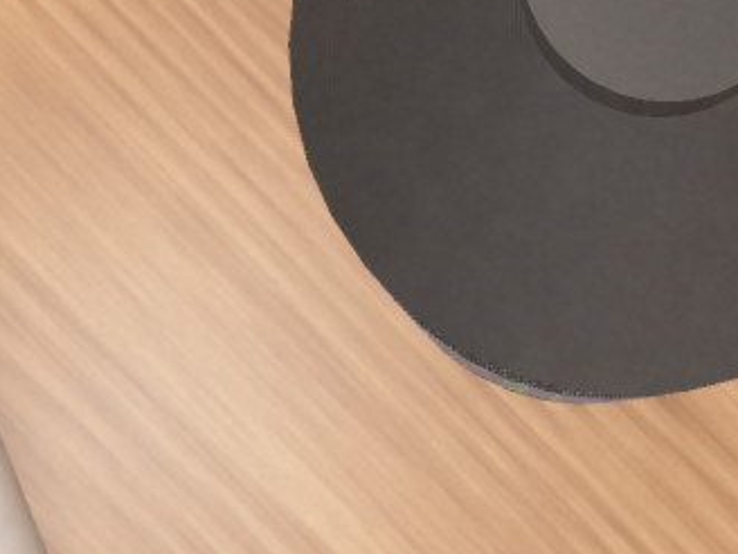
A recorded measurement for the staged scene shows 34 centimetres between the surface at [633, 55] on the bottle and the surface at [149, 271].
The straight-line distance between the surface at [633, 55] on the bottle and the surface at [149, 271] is 34 centimetres.
